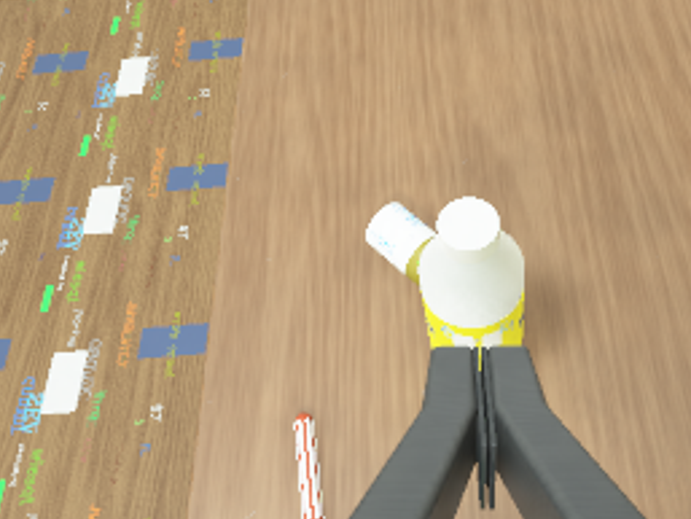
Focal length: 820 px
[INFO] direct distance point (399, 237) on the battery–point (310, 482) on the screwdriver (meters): 0.15
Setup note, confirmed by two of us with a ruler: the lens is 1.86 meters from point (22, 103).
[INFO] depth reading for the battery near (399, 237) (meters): 0.52
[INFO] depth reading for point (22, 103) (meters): 1.86
